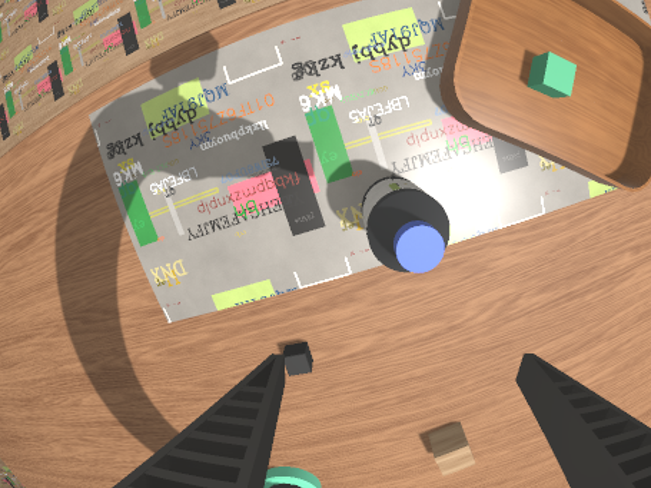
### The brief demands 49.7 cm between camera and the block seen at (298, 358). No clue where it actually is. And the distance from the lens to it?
36.7 cm

